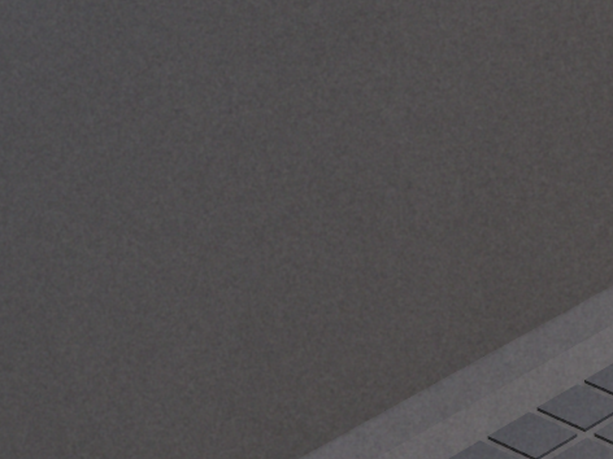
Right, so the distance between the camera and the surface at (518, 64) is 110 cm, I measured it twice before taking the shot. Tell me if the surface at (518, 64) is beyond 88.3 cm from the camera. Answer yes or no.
yes
